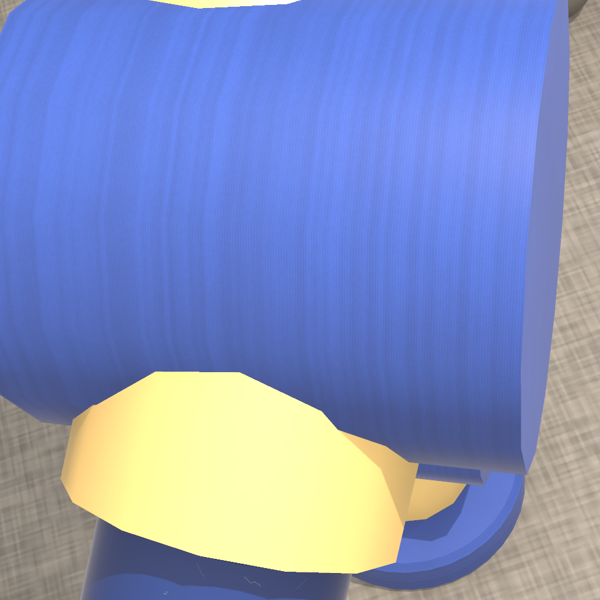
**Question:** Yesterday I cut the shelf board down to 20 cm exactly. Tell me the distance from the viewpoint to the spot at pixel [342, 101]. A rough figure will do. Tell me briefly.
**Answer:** I'd estimate 25 cm.

